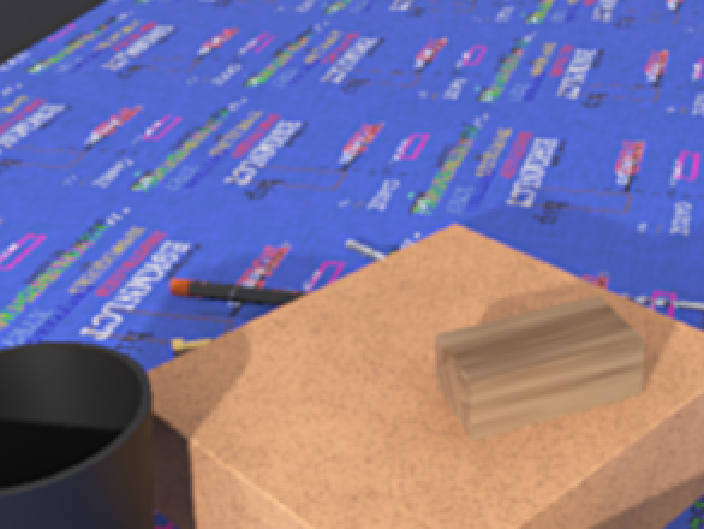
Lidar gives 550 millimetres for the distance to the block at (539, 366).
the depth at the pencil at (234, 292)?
around 836 millimetres
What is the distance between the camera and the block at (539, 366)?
550 millimetres
